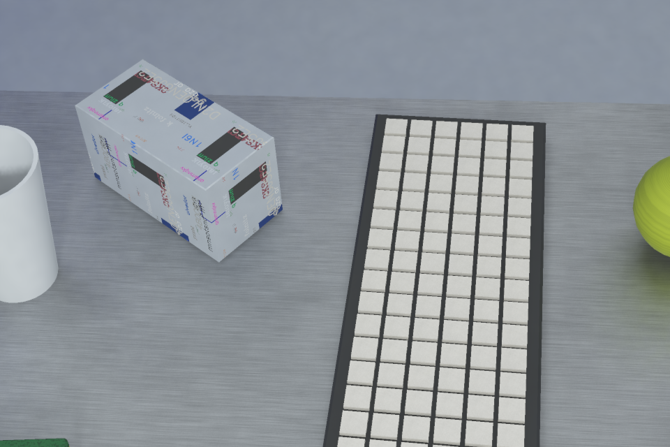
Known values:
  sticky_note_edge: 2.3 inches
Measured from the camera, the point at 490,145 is 35.1 inches away.
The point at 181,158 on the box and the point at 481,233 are 8.4 inches apart.
